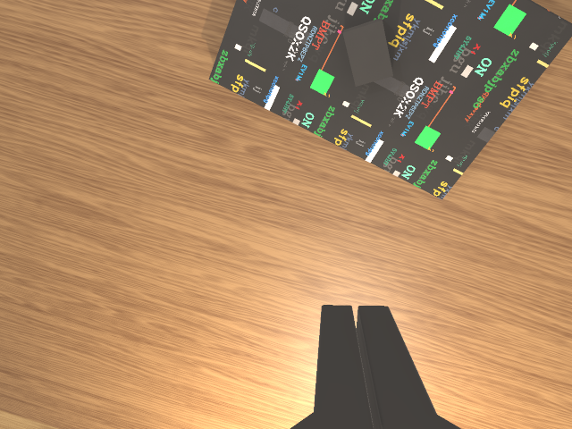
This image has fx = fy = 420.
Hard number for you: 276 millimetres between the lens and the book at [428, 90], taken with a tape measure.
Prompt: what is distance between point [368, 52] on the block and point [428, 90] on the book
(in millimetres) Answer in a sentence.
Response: A string stretched from point [368, 52] on the block to point [428, 90] on the book would measure 51 millimetres.

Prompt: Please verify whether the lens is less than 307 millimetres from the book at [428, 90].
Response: Yes

